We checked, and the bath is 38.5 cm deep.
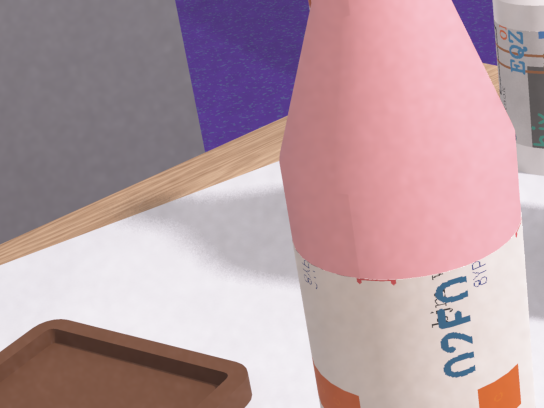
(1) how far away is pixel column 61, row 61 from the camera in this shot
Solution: 97.6 cm
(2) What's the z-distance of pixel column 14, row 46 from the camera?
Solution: 94.6 cm
